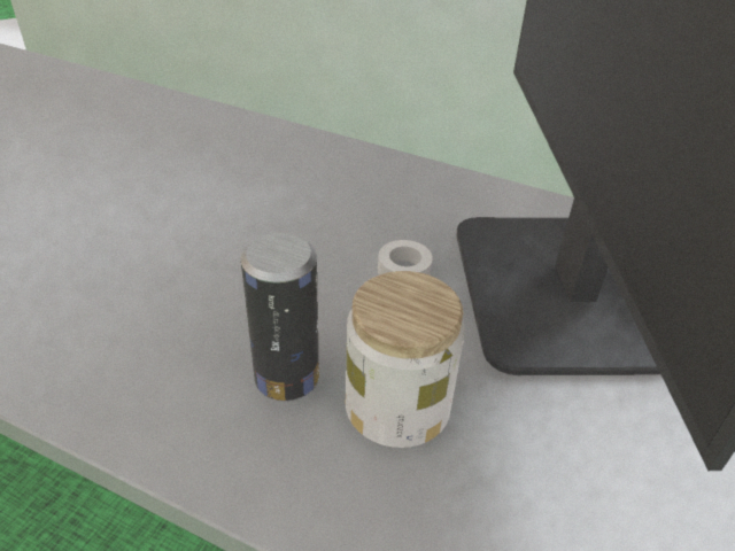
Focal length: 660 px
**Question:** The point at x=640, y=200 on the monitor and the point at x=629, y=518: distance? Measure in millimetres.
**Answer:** 222 mm

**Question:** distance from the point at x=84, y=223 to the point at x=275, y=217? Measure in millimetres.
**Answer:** 200 mm

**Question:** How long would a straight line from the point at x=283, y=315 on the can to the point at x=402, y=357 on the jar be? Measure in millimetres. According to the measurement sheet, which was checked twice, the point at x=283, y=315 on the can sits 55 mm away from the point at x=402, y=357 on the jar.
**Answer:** 55 mm

